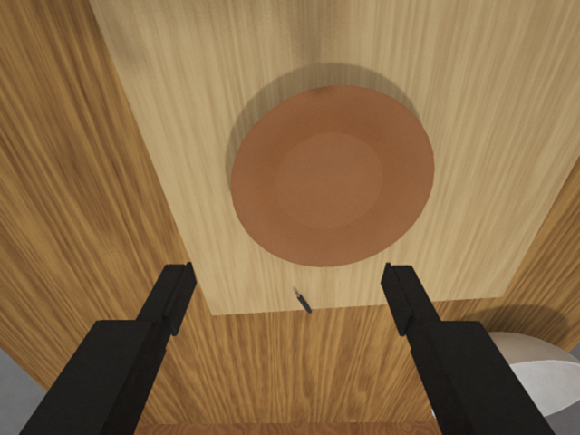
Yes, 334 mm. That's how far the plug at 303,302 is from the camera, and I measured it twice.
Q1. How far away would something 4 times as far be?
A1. 1336 mm

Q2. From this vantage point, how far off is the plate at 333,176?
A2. around 241 mm

